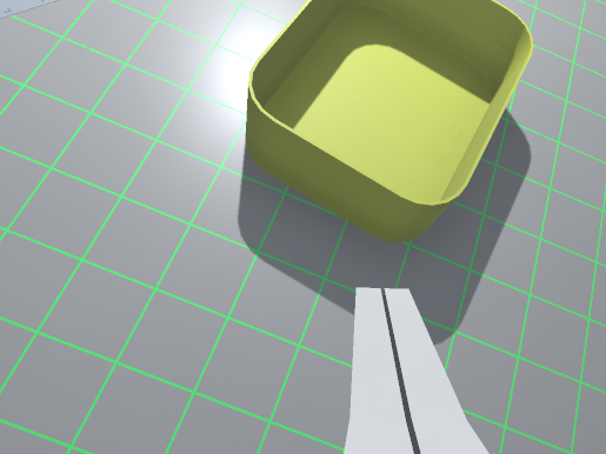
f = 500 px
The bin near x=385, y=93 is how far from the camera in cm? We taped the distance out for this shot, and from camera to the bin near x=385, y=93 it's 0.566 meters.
56.6
